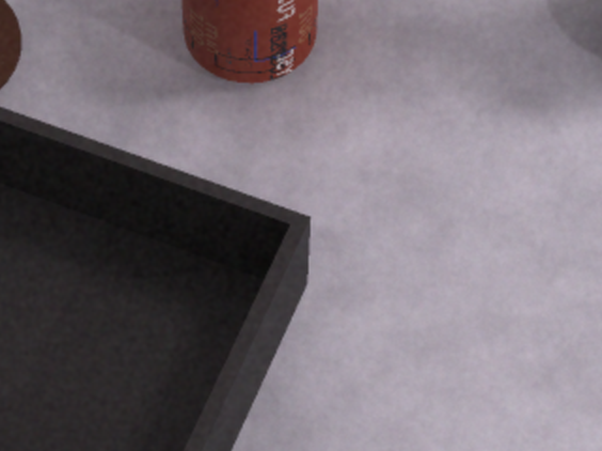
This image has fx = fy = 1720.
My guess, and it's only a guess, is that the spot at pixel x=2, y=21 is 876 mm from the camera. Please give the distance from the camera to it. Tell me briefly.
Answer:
Depth: 1061 mm.
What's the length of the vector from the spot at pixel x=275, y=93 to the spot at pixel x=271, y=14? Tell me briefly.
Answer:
72 mm
